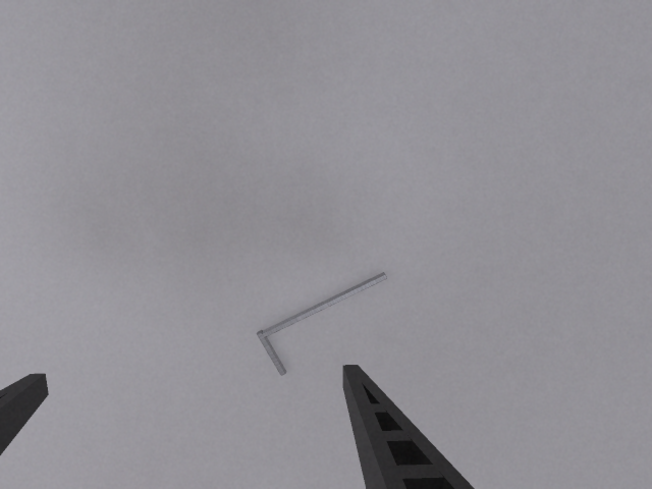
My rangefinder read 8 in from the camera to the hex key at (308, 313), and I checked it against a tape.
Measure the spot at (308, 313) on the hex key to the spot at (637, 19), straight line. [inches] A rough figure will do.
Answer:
7 in
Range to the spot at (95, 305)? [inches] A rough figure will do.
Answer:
8 in
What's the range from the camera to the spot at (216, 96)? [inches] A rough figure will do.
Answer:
7 in
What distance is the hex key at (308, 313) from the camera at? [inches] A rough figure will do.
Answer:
8 in
